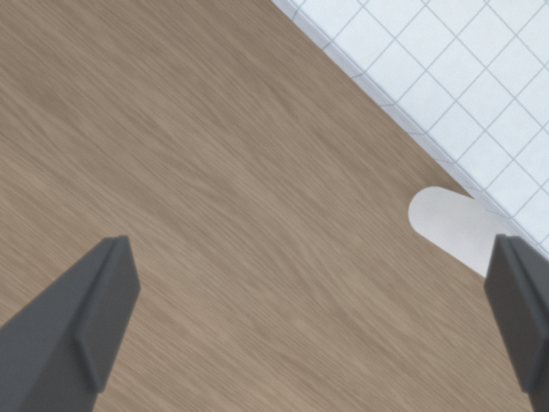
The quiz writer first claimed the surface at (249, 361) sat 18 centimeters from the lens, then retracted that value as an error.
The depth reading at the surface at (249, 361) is 97.7 centimeters.
